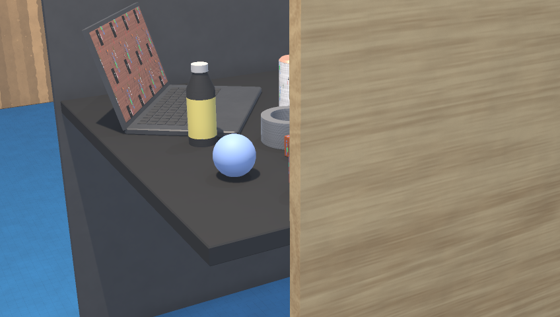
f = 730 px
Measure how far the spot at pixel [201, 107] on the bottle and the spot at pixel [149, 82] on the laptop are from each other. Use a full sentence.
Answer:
Measured point to point, the spot at pixel [201, 107] on the bottle and the spot at pixel [149, 82] on the laptop are 12.1 in apart.
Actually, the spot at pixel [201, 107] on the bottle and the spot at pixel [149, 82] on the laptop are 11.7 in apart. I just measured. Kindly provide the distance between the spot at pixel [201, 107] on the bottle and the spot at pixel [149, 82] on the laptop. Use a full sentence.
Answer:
Going straight from the spot at pixel [201, 107] on the bottle to the spot at pixel [149, 82] on the laptop covers 11.7 in.
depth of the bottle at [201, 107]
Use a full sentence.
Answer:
Measured from the camera, the bottle at [201, 107] is 48.6 in away.
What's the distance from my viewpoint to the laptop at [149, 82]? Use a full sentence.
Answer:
In camera coordinates, the laptop at [149, 82] has a depth of 58.7 in.
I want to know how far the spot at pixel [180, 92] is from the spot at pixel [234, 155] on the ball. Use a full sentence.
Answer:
From the spot at pixel [234, 155] on the ball to the spot at pixel [180, 92] it is 19.3 in.
